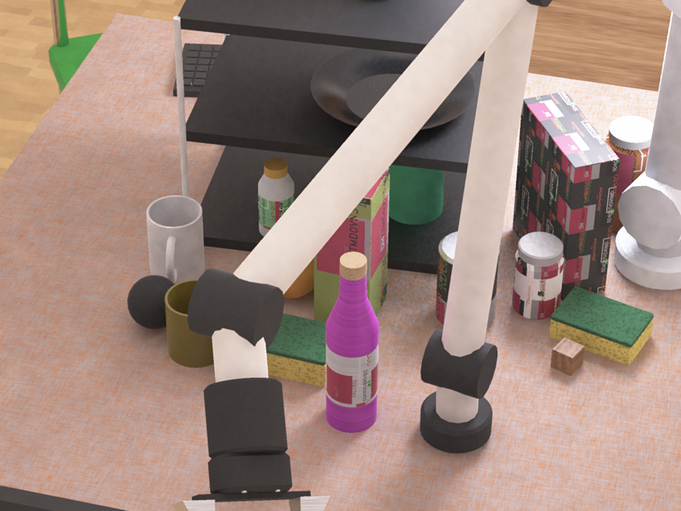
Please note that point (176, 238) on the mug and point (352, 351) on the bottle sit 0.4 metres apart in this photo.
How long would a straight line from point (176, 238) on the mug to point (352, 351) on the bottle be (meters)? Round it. You said it's 0.4 metres.
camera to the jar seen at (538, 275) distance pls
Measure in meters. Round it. It's 2.7 metres away.
